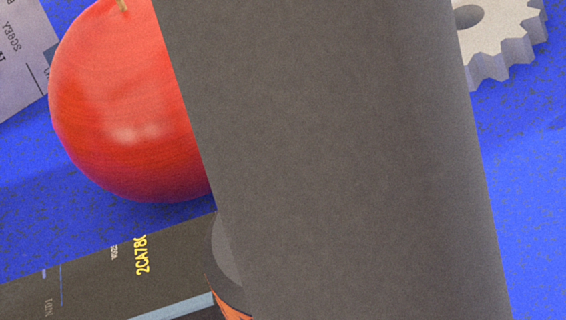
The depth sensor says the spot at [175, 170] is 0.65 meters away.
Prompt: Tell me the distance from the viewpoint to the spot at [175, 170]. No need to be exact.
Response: 0.65 meters

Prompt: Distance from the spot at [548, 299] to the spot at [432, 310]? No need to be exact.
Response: about 0.26 meters

